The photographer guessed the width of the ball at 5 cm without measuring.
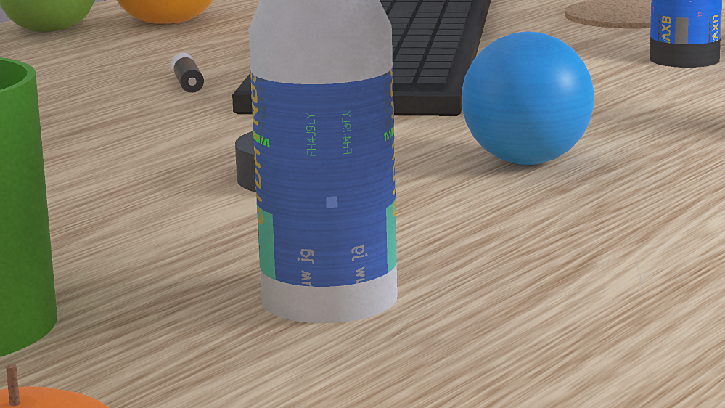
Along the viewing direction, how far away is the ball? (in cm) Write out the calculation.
Physical size ≈ 6.5 cm
Endpoints: (461, 98), (593, 98)
Apparent size = 593 - 461 = 132 px
Focal length ≈ 1640 px
Distance = focal length × physical size / apparent size = 1640 × 6.5 / 132 = 80.8 cm
